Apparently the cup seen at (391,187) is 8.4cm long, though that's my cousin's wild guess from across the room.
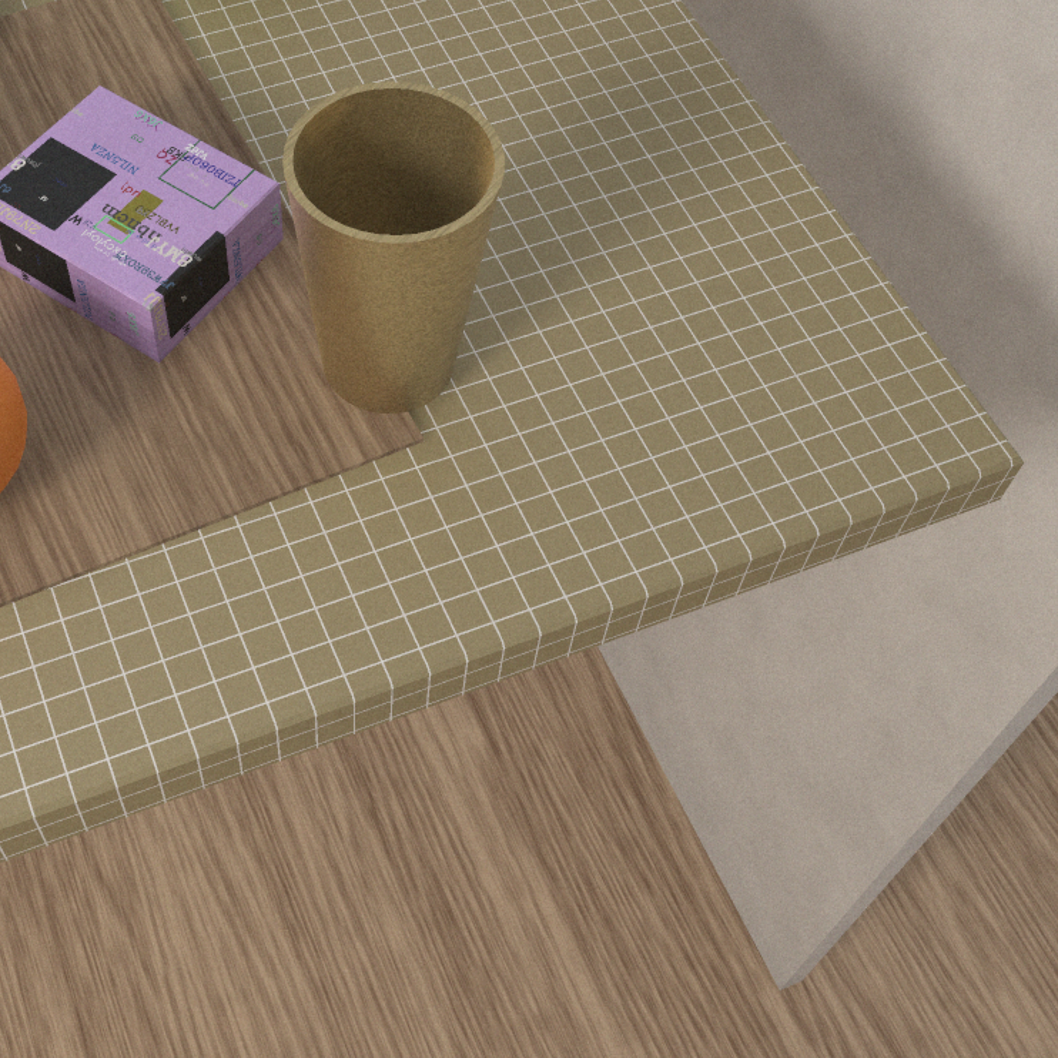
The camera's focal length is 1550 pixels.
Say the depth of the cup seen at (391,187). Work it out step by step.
Real size ≈ 10.6 cm
Edges: (335, 390), (413, 84)
Size in the image = sqrt((413 - 335)^2 + (390 - 84)^2) = 316 px
Distance = focal length * real size / size in the image = 1550 * 10.6 / 316 = 52.0 cm
